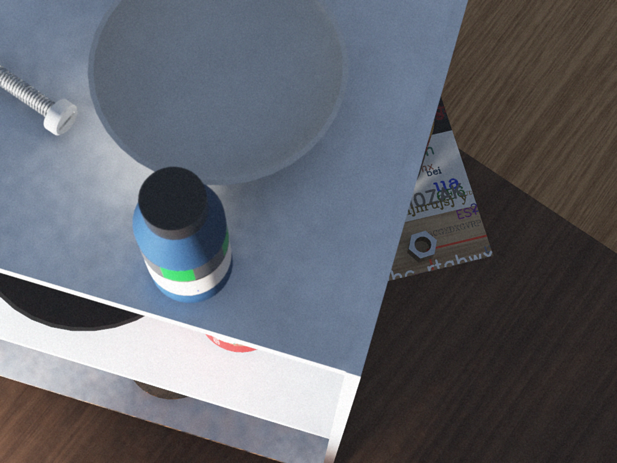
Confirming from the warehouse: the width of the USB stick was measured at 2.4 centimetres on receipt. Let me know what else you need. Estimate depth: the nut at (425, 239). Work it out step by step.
Physical size ≈ 2.6 cm
Edges: (409, 243), (434, 249)
Size in the image = sqrt((434 - 409)^2 + (249 - 243)^2) = 26 px
Focal length ≈ 1040 px
Distance = focal length * physical size / size in the image = 1040 * 2.6 / 26 = 104.0 cm
